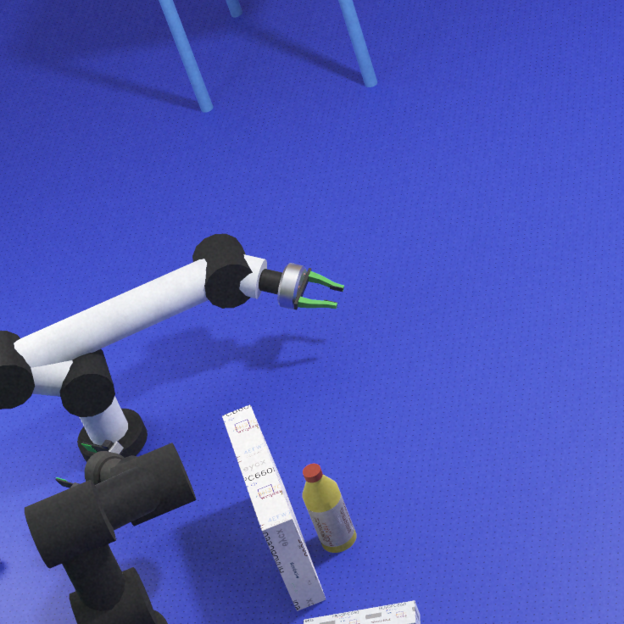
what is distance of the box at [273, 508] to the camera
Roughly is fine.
2.9m.
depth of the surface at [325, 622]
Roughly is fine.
2.9m.
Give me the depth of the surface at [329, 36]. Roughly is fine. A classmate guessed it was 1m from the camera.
4.3m.
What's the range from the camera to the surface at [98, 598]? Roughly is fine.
2.9m.
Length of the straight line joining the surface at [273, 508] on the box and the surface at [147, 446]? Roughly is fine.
0.5m.
